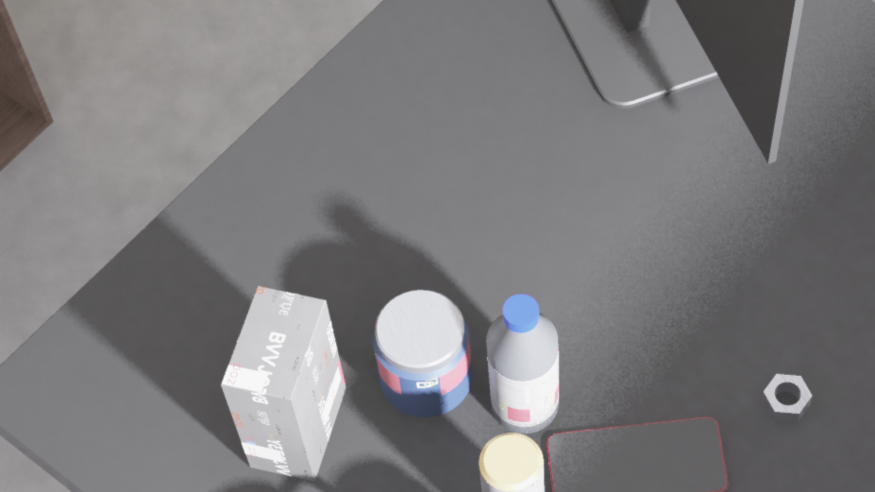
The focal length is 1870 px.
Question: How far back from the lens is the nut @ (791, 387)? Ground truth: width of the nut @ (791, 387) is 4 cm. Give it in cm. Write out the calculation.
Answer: Actual span = 4.0 cm, as given
Edges: (763, 396), (810, 400)
Apparent span = √((810 - 763)² + (400 - 396)²) = 47 px
Depth = focal length · actual span / apparent span = 1870 · 4.0 / 47 = 159.1 cm
